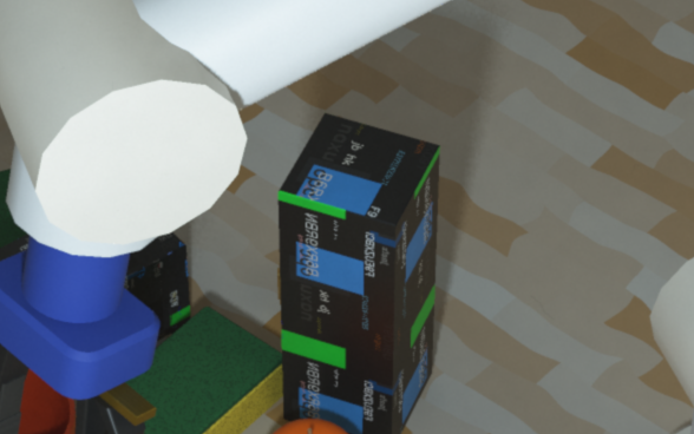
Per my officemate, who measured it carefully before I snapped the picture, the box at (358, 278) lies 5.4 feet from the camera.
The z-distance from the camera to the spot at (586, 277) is 6.1 feet.
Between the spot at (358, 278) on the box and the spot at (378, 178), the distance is 0.2 feet.
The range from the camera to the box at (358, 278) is 5.4 feet.
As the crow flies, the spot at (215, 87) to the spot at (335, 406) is 1.7 feet.
